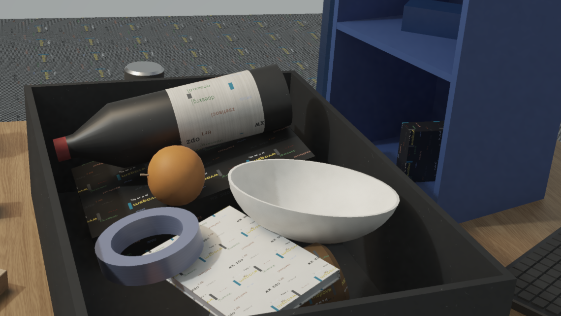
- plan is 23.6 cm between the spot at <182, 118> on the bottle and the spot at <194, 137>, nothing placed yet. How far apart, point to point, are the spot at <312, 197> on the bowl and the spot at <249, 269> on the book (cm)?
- It comes to 19.2 cm.
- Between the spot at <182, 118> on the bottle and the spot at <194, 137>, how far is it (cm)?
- About 3.1 cm.
